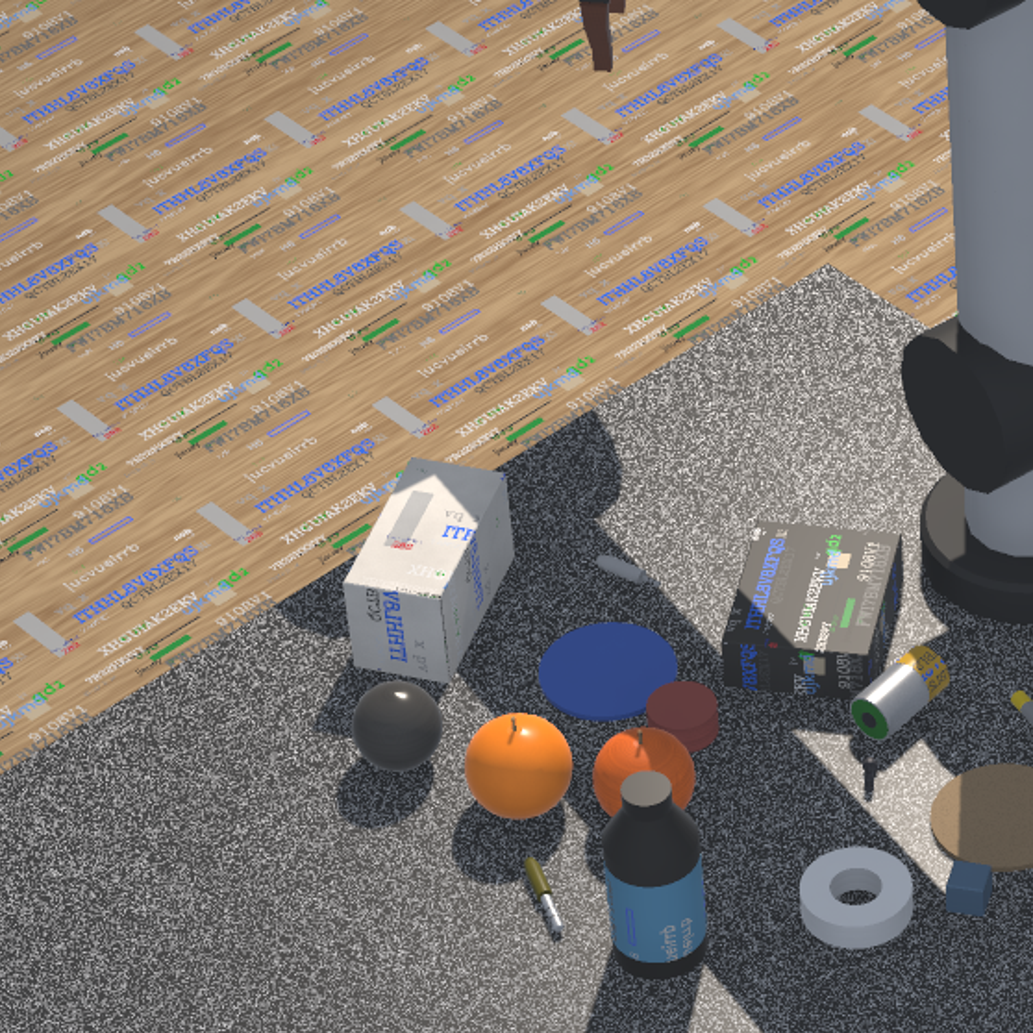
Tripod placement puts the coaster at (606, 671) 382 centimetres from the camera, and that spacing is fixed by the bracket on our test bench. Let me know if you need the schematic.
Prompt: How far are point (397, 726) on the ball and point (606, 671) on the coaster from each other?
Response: Straight line: 17 centimetres.

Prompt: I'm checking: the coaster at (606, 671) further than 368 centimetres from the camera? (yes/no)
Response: yes

